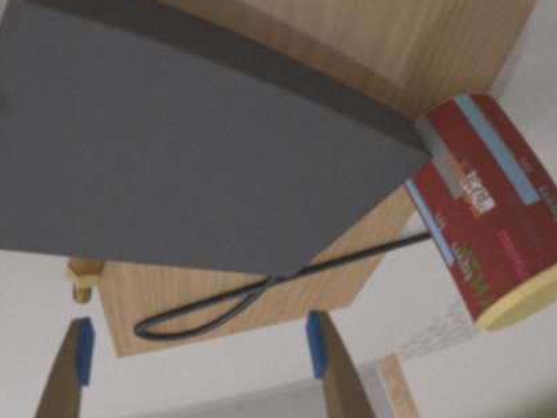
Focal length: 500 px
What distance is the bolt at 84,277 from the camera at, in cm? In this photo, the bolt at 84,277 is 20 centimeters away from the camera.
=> 20
